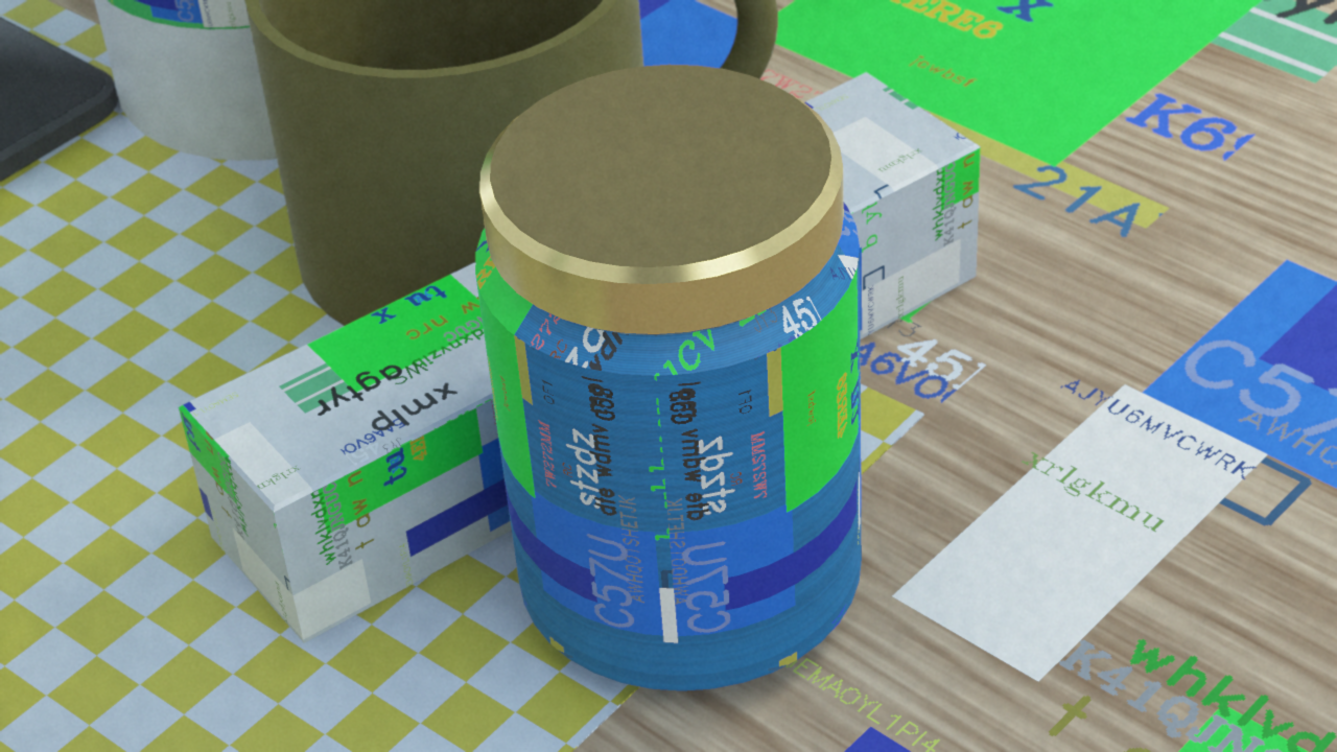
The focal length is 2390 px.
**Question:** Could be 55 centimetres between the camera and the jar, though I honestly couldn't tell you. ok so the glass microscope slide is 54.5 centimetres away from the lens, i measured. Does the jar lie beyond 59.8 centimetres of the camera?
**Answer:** No

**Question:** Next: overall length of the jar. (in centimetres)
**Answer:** 12 centimetres

